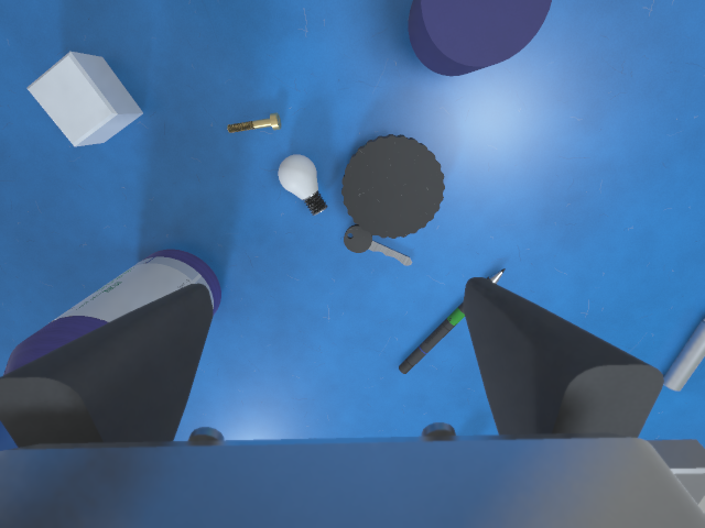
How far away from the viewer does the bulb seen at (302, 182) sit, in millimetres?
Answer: roughly 224 millimeters
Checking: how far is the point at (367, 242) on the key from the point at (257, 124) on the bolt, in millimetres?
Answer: roughly 99 millimeters
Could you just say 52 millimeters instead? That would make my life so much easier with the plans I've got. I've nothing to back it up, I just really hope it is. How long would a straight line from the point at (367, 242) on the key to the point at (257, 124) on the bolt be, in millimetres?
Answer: roughly 99 millimeters
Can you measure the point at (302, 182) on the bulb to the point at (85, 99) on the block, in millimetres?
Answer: roughly 122 millimeters
